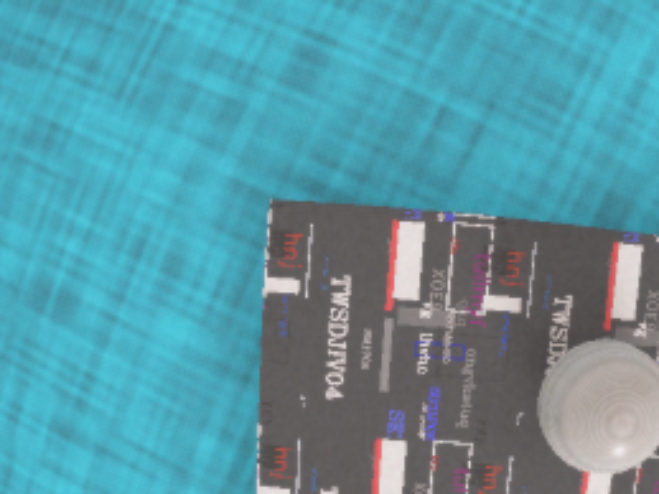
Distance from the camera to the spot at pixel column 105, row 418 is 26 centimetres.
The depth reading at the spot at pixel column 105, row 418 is 26 centimetres.
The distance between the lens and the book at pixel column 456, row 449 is 22.3 centimetres.
